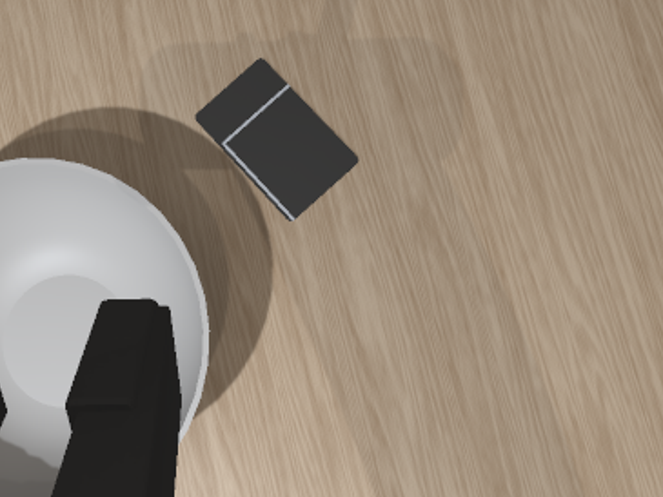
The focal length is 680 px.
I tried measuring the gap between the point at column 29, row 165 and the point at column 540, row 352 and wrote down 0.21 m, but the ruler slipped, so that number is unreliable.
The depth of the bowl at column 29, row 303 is 0.37 m.
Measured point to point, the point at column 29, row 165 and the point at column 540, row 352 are 0.29 m apart.
